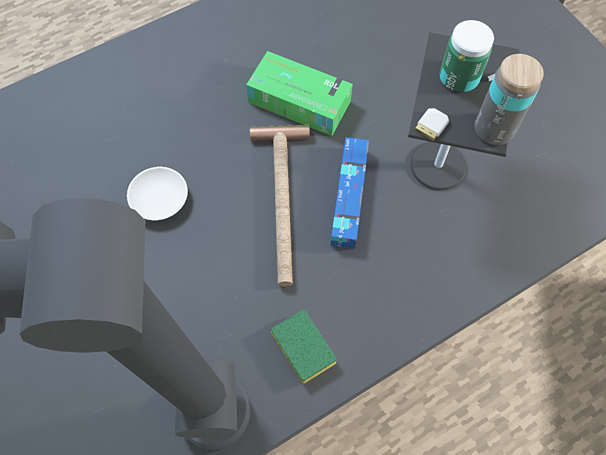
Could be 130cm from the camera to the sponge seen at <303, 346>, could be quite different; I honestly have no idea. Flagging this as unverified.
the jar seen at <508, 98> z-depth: 89.3cm
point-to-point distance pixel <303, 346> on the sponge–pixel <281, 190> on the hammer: 28.4cm
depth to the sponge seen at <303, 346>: 107.7cm
